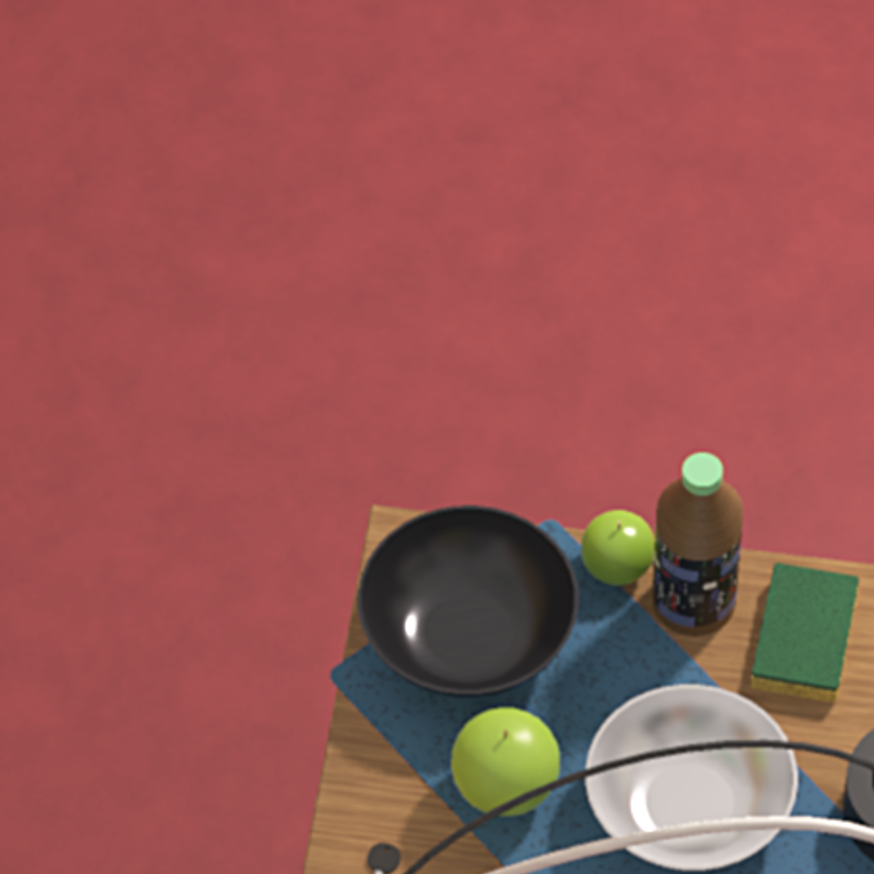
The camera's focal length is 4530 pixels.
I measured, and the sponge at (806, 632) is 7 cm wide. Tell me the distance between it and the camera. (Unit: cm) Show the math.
Real span ≈ 7.0 cm (given)
Edges: (761, 624), (847, 640)
Span in the image = √((847 − 761)² + (640 − 624)²) = 87 px
Distance from the camera = focal length × real span / span in the image = 4530 × 7.0 / 87 = 364.5 cm
